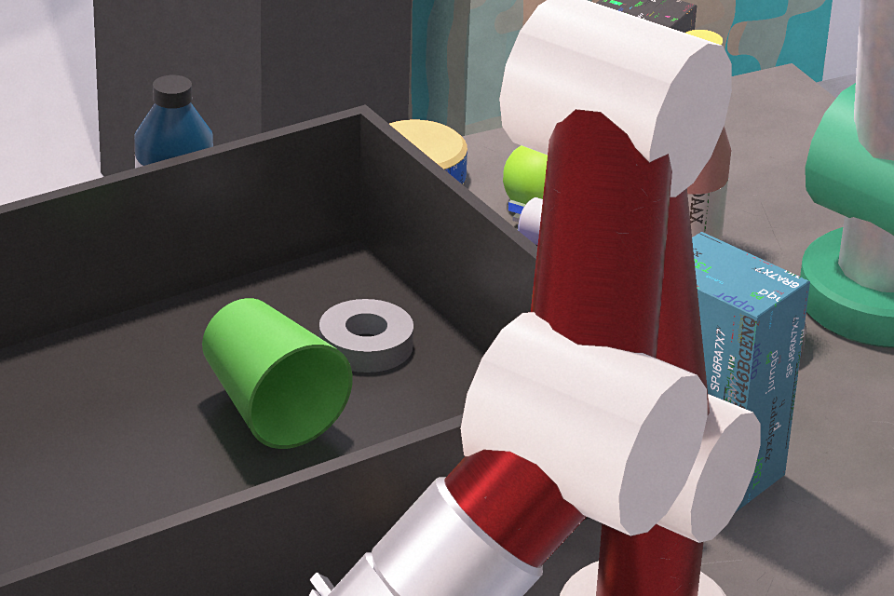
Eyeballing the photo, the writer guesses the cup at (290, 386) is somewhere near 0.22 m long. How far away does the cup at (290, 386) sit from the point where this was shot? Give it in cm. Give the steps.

True size ~ 11.5 cm
Edge pixels: (203, 332), (335, 420)
Apparent size = sqrt((335 - 203)**2 + (420 - 332)**2) = 159 px
Focal length ~ 2620 px
Distance = focal length * true size / apparent size = 2620 * 11.5 / 159 = 189.5 cm
